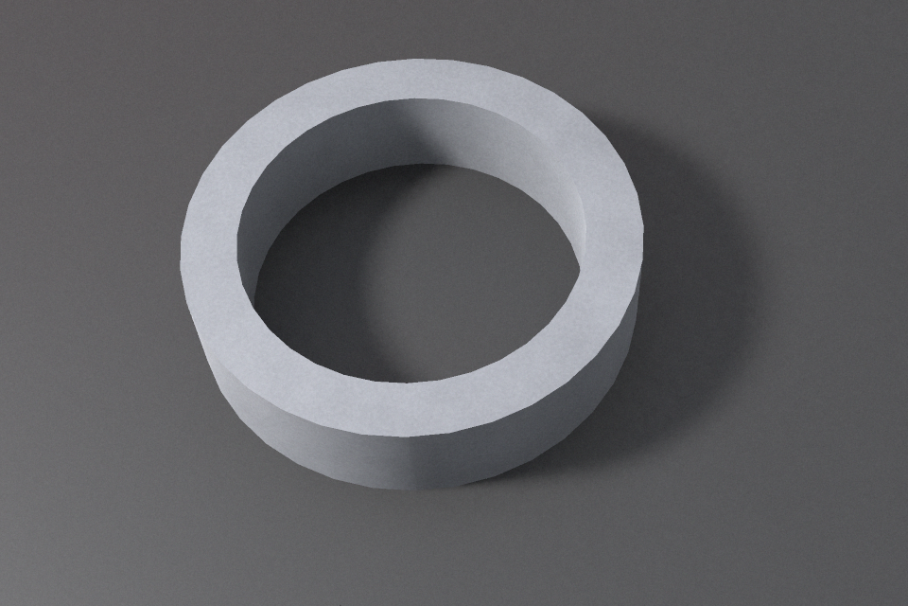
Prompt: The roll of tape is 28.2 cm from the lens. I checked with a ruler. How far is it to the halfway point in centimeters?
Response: 14.1

